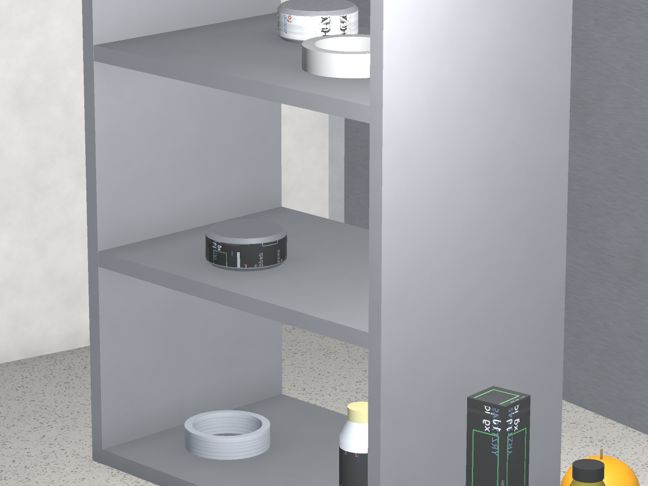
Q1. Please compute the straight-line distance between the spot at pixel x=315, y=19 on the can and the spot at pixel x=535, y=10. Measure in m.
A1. 0.26 meters

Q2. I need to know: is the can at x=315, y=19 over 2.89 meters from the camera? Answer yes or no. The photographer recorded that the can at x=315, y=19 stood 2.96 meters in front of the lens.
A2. yes

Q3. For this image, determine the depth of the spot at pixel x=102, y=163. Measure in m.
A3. 3.01 meters

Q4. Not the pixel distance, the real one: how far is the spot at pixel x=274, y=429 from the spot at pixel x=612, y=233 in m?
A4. 0.48 meters

